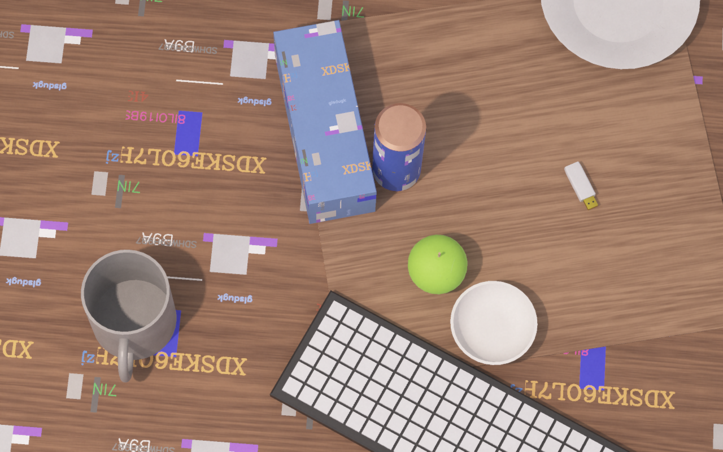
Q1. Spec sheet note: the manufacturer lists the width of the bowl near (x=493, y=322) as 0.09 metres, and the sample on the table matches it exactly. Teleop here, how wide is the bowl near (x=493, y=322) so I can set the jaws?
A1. 0.09 metres

